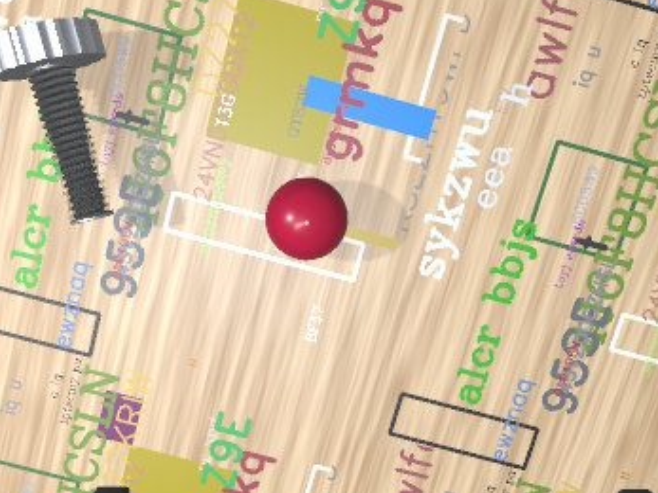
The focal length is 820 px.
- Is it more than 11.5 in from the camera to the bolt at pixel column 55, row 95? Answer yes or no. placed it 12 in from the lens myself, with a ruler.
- yes
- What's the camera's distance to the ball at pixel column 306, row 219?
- about 12.2 in
